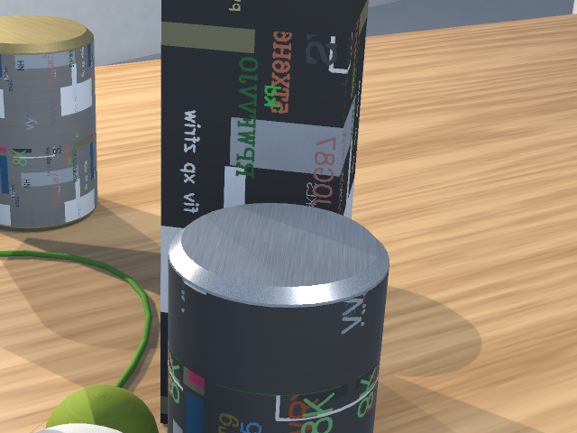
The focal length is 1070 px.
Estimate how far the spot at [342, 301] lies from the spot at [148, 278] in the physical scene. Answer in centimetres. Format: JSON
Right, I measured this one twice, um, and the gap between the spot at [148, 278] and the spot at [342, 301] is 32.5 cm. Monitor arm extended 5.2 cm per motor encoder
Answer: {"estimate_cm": 32.5}
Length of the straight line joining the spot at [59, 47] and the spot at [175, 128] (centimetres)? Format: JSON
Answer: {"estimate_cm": 26.8}
